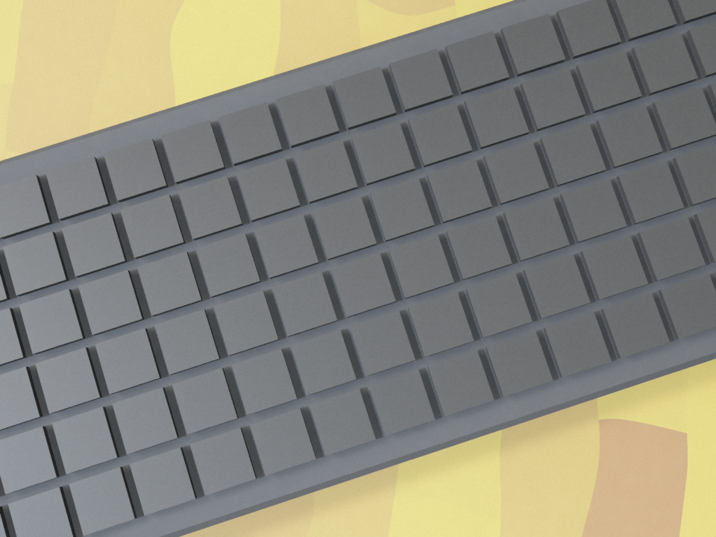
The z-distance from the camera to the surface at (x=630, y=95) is 31 centimetres.
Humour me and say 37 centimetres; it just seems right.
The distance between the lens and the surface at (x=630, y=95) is 31 centimetres.
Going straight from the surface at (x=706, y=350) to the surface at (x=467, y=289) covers 8 centimetres.
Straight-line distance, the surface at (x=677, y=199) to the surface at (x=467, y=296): 7 centimetres.
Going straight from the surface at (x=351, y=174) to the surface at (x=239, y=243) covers 4 centimetres.
